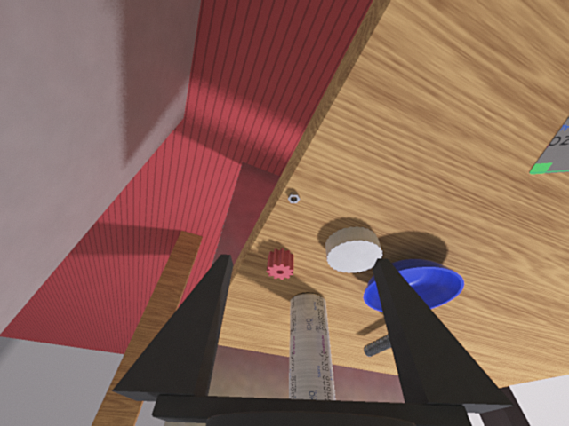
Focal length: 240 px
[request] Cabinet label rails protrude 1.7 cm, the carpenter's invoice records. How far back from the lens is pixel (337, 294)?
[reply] approx. 34.6 cm
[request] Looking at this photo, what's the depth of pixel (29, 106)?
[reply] approx. 31.5 cm
